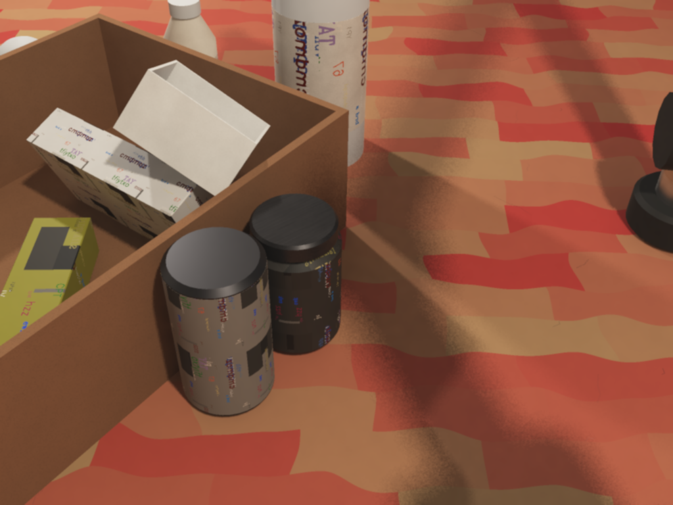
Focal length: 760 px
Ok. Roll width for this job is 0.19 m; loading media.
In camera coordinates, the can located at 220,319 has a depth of 0.461 m.
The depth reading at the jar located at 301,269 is 0.512 m.
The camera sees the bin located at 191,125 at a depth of 0.543 m.
